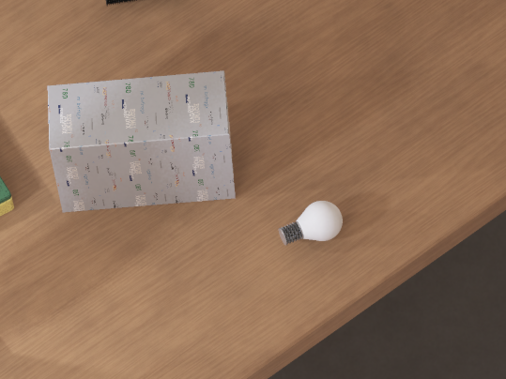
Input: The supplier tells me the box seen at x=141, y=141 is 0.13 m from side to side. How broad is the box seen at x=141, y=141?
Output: 0.13 m
